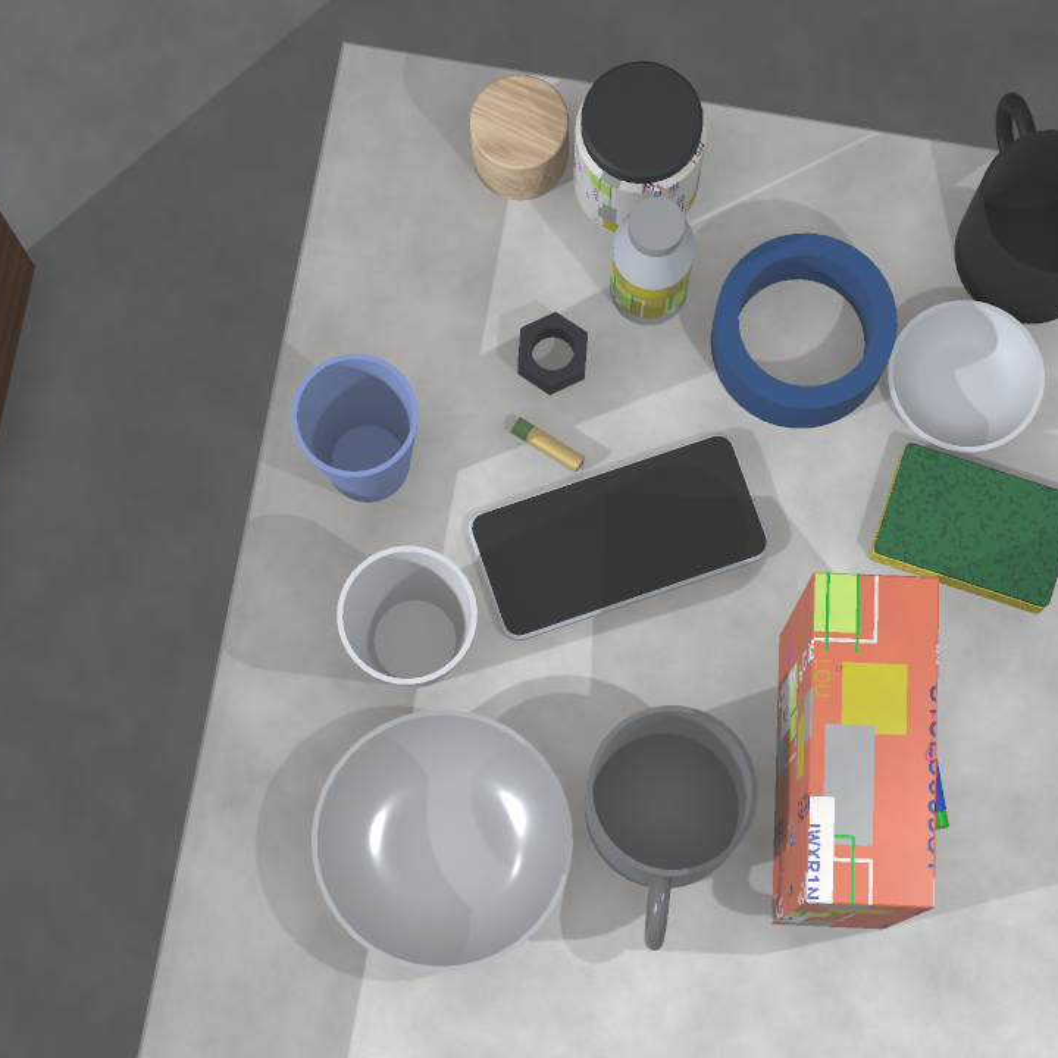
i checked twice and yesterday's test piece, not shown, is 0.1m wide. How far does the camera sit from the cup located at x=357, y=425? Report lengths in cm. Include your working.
True span ≈ 7.5 cm
Endpoints: (312, 370), (408, 472)
Apparent span = √((408 - 312)² + (472 - 370)²) = 140 px
Focal length ≈ 2710 px
Distance from the camera = focal length · true span / apparent span = 2710 · 7.5 / 140 = 145.2 cm
